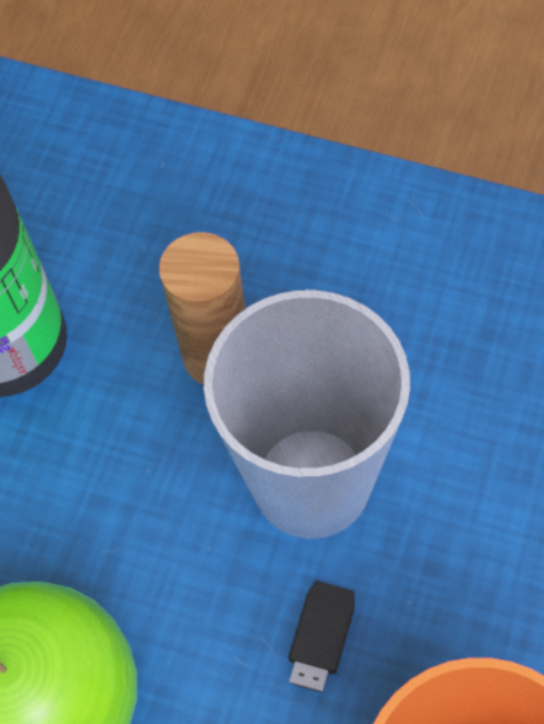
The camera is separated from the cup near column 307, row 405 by 514 millimetres.
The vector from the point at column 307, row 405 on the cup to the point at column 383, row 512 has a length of 58 millimetres.
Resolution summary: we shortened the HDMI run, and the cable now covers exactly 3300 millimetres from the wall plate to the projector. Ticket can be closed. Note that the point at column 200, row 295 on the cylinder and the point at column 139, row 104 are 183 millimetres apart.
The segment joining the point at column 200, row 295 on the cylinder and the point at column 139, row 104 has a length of 183 millimetres.
